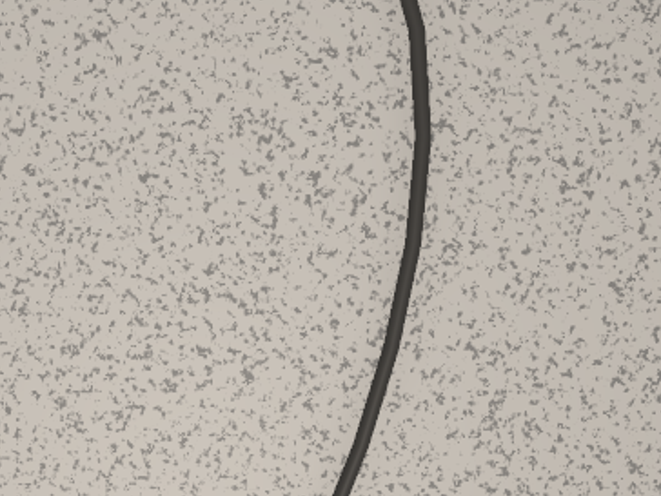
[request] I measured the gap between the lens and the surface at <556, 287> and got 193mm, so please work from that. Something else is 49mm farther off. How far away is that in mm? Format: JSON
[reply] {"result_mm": 242}
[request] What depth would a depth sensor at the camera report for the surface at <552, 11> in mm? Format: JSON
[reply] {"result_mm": 189}
